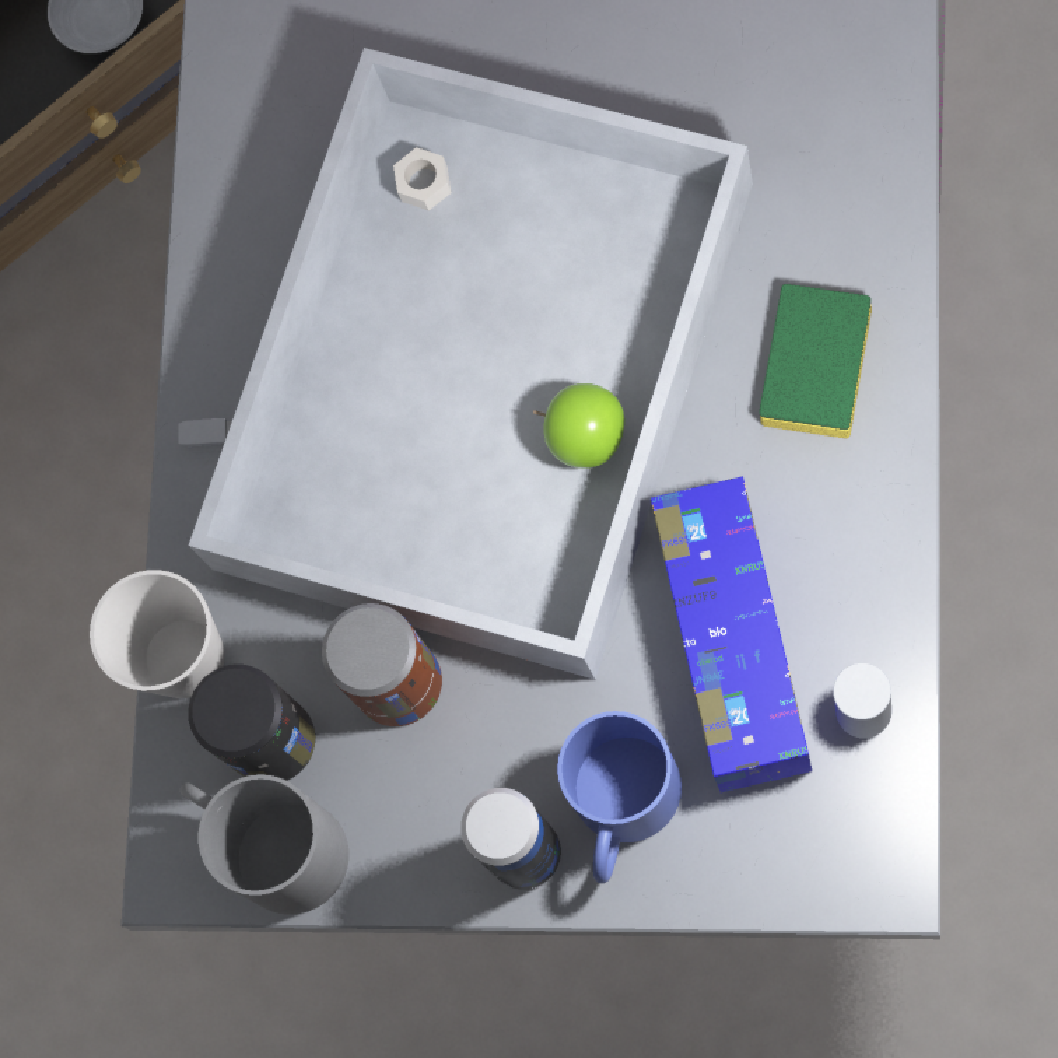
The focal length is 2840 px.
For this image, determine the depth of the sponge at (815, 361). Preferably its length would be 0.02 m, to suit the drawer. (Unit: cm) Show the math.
True span ≈ 10.8 cm
Edge pixels: (803, 431), (827, 290)
Apparent span = √((827 - 803)² + (431 - 290)²) = 143 px
Depth = focal length · true span / apparent span = 2840 · 10.8 / 143 = 214.5 cm
